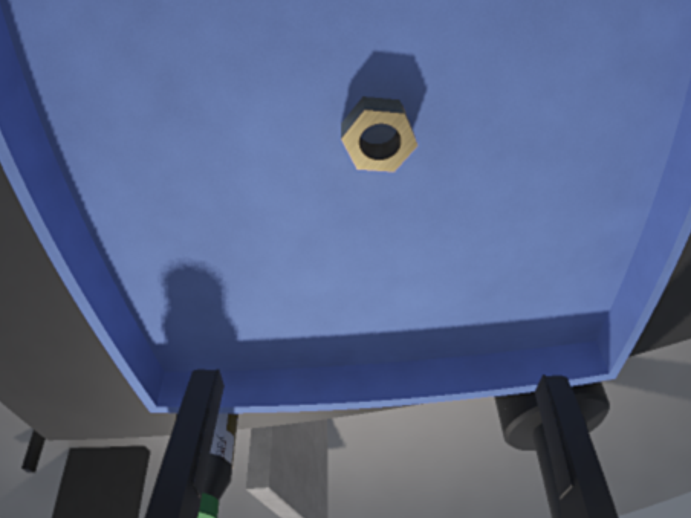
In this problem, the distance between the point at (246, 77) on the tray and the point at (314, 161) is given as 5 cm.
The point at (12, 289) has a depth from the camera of 28 cm.
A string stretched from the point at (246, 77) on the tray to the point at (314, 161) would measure 5 cm.
